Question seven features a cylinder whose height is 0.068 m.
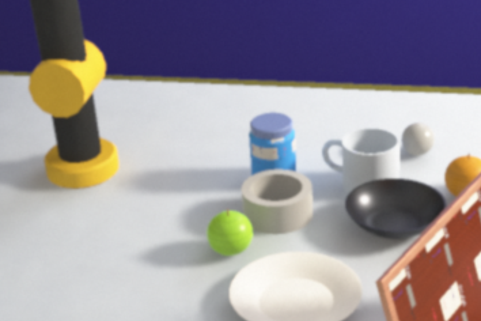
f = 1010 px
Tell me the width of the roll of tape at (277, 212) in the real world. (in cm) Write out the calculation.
Depth ≈ 145.1 cm
Edges: (242, 201), (311, 201)
Size in the image = 311 − 242 = 69 px
Actual size = depth × size in the image ÷ focal length = 145.1 × 69 ÷ 1010 = 9.9 cm
